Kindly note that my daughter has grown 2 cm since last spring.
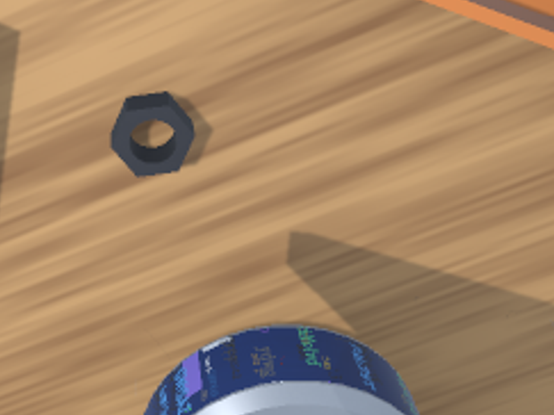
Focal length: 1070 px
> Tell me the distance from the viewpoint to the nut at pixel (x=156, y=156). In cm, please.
28.4 centimeters
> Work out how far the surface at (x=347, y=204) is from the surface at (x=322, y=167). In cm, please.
1.4 centimeters
